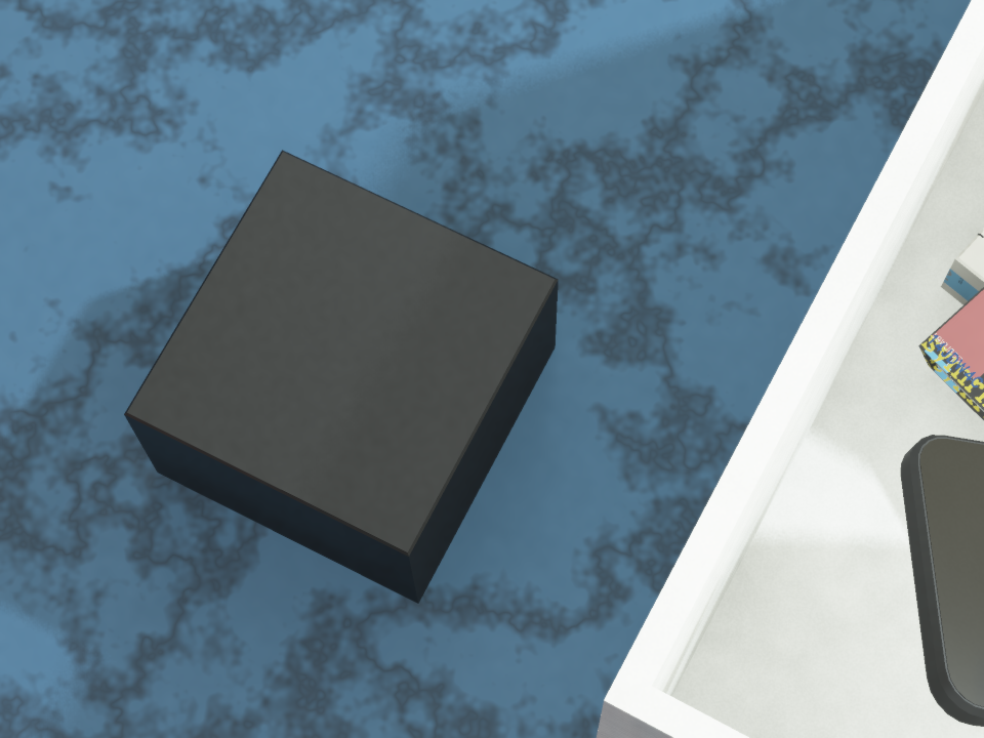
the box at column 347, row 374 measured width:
114 millimetres.
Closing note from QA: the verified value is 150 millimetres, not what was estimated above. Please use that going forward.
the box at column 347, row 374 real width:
150 millimetres.
